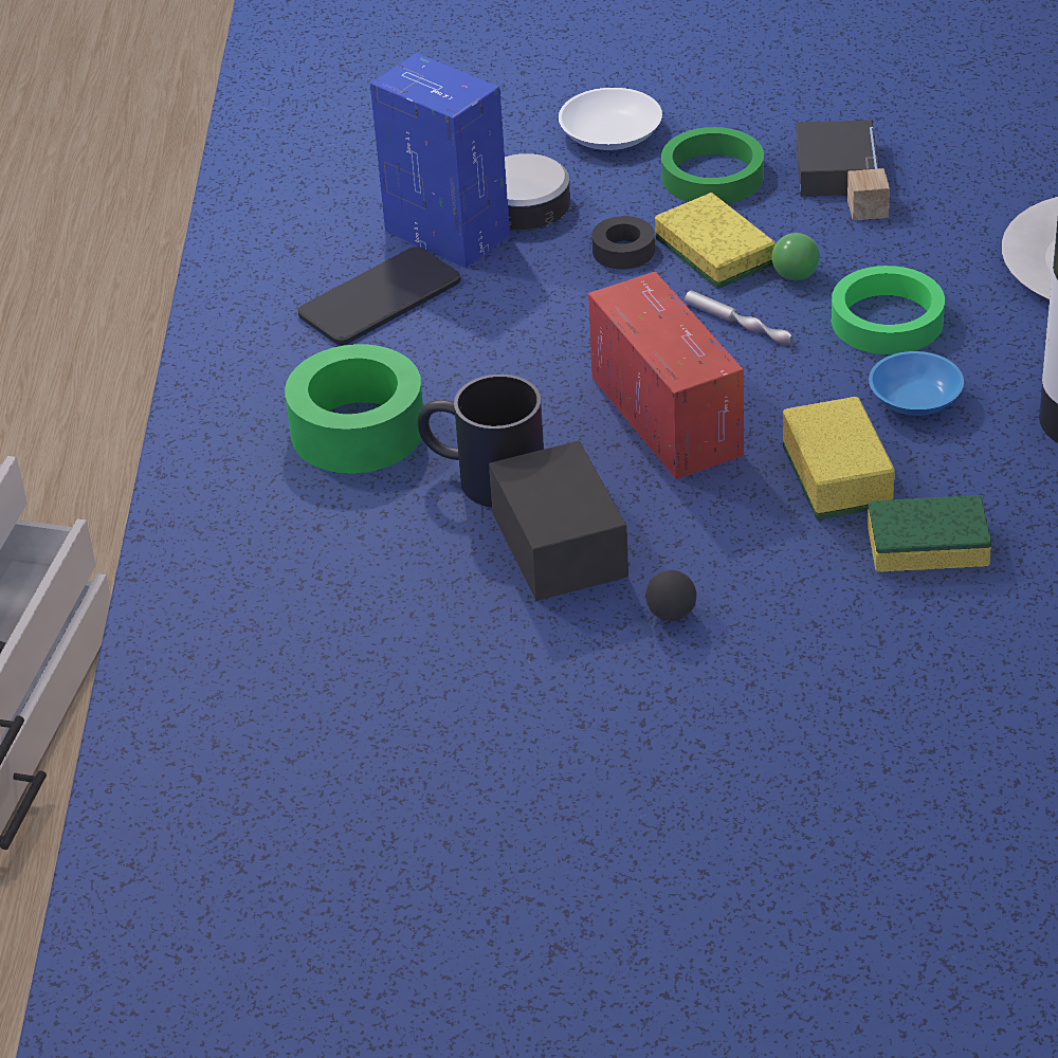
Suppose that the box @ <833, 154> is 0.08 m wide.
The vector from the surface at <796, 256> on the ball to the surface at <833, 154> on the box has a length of 0.19 m.
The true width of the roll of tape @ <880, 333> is 0.11 m.
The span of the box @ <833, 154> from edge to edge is 0.08 m.
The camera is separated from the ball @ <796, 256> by 2.63 m.
